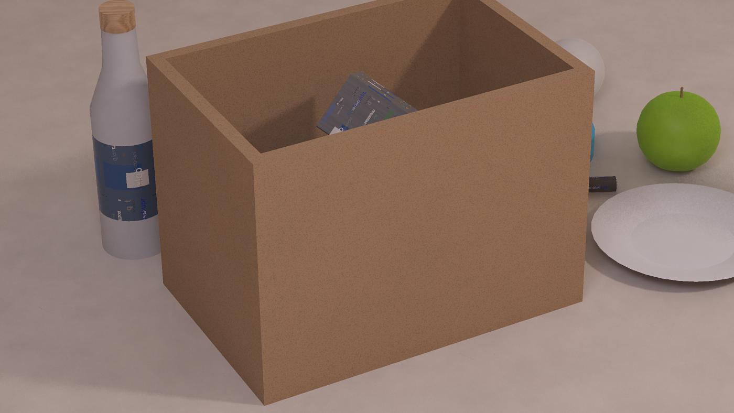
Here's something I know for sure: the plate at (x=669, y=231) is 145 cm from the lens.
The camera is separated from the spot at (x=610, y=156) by 155 cm.
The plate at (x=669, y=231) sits 145 cm from the camera.
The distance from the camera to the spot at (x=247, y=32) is 134 cm.
